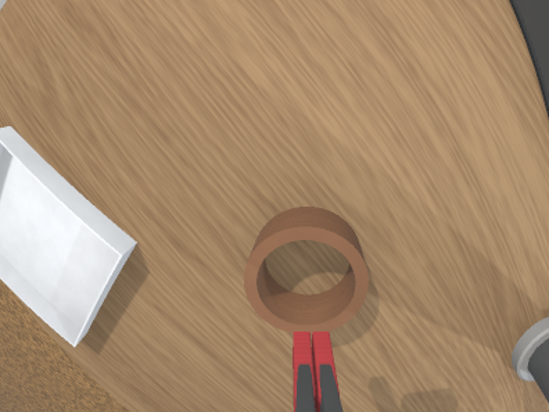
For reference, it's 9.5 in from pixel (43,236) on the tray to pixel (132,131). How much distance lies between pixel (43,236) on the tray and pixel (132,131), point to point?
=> 9.5 in
